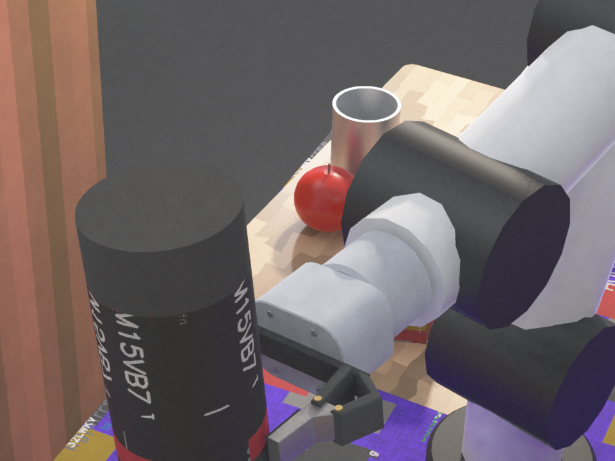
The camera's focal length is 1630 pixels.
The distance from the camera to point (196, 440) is 34.4 inches.
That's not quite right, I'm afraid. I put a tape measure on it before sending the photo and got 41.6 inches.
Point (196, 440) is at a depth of 41.6 inches.
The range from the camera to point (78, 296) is 100.6 inches.
